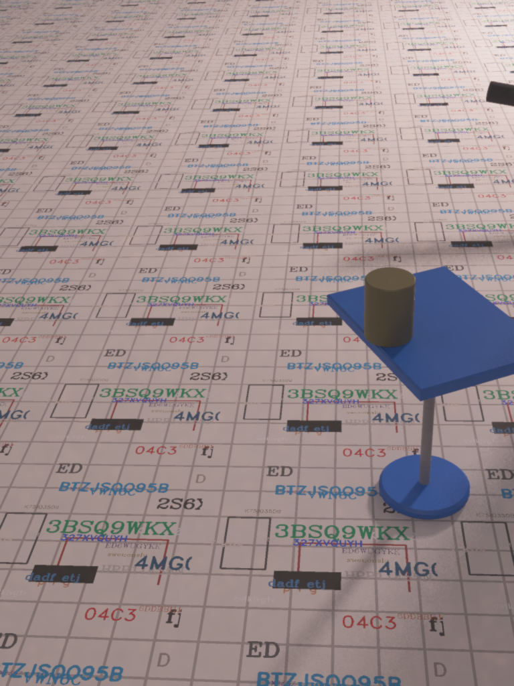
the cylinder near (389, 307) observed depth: 0.49 m.
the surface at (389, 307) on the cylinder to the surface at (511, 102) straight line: 0.55 m.
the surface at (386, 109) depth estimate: 1.27 m.
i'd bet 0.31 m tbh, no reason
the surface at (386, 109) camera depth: 1.27 m.
